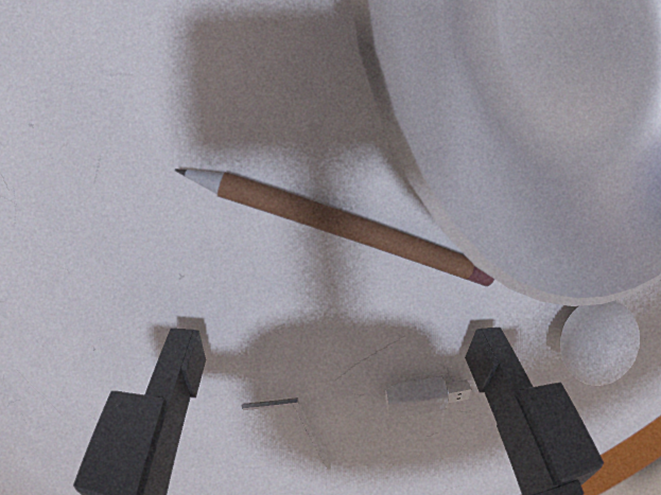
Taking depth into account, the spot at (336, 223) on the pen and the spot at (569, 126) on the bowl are 8.6 cm apart.
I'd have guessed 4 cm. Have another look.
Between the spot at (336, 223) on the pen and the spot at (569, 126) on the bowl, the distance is 8.6 cm.
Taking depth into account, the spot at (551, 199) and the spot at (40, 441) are 37.9 cm apart.
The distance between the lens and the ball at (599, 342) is 11.5 cm.
